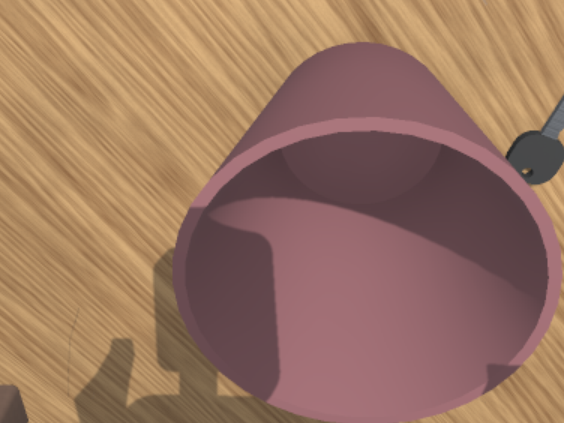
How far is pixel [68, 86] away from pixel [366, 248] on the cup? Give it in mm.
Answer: 118mm
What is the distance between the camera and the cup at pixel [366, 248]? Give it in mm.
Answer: 223mm
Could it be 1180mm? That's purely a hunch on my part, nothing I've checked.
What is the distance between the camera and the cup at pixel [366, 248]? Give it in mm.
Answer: 223mm
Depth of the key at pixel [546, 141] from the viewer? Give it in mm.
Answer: 221mm
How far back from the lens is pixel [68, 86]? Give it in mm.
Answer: 231mm
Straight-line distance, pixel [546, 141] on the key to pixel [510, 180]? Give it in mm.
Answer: 99mm
